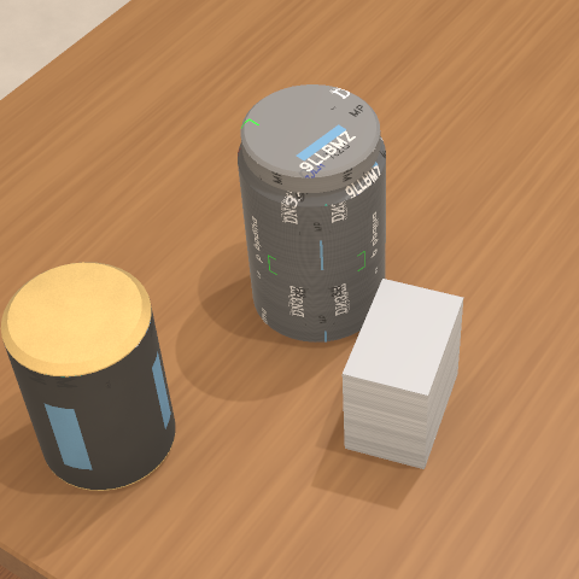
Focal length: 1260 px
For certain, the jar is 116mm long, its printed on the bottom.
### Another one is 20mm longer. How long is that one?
136mm

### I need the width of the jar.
about 60mm

